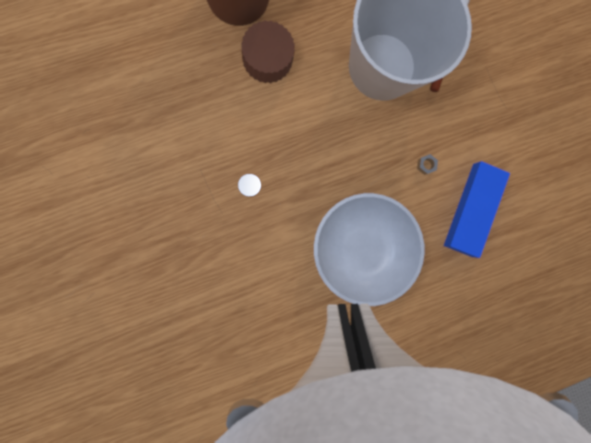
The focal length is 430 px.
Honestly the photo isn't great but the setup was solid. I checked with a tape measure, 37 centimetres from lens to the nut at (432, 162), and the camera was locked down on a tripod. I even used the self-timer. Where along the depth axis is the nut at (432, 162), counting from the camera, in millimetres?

Seen from the camera, the nut at (432, 162) lies at a depth of 370 mm.

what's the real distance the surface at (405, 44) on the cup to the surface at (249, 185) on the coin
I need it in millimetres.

In the real scene, the surface at (405, 44) on the cup and the surface at (249, 185) on the coin are separated by 180 mm, point to point.

